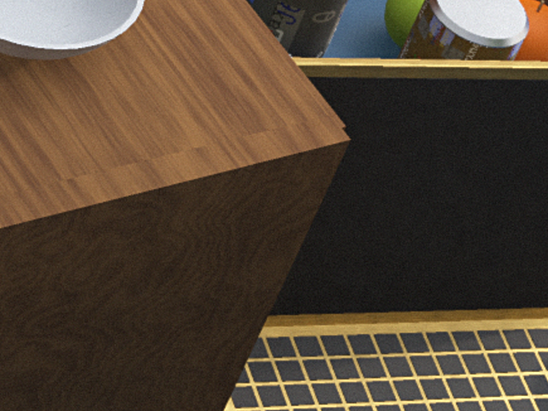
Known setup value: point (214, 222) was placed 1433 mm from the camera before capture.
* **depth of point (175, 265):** 1445 mm
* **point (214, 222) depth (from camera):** 1433 mm
